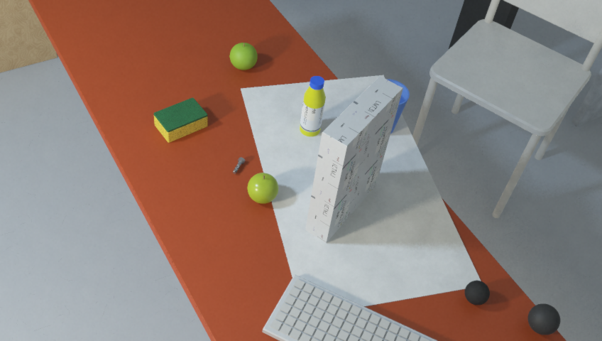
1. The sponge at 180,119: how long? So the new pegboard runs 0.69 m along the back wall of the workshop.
About 0.11 m
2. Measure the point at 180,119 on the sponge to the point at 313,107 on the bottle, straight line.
About 0.29 m
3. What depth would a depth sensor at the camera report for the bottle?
About 1.48 m
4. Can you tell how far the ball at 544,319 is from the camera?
About 1.24 m
